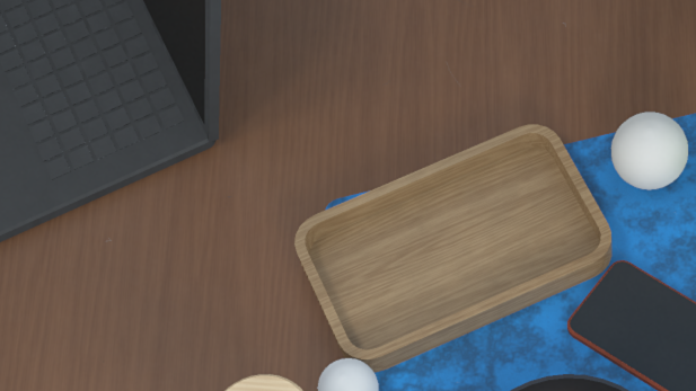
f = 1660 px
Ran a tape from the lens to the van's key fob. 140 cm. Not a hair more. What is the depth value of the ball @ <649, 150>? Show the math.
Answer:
Physical size: about 5.5 cm
Edge pixels: (611, 150), (687, 150)
Apparent size = 687 - 611 = 76 px
Depth = focal length * physical size / apparent size = 1660 * 5.5 / 76 = 120.1 cm
